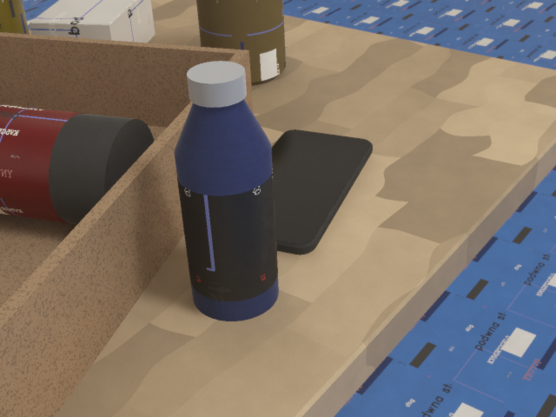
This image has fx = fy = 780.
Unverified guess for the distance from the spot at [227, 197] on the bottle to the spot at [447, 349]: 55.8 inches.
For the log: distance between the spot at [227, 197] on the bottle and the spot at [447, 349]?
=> It's about 38.8 inches.
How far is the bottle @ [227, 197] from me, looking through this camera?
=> It's roughly 16.2 inches from the lens.
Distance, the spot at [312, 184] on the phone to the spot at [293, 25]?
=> About 14.5 inches apart.
